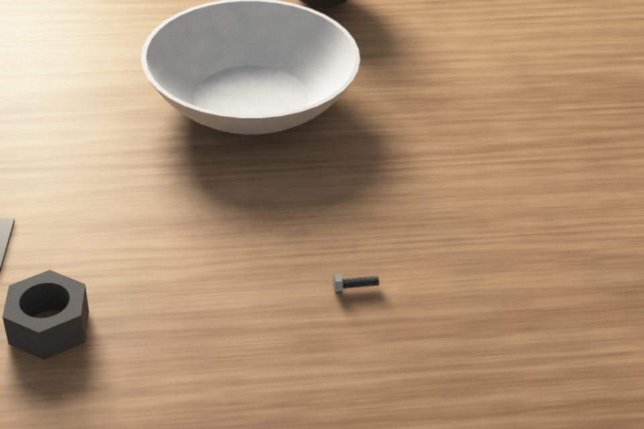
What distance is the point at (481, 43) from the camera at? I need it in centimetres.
79.5
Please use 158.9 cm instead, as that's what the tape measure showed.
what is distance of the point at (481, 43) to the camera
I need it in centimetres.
158.9
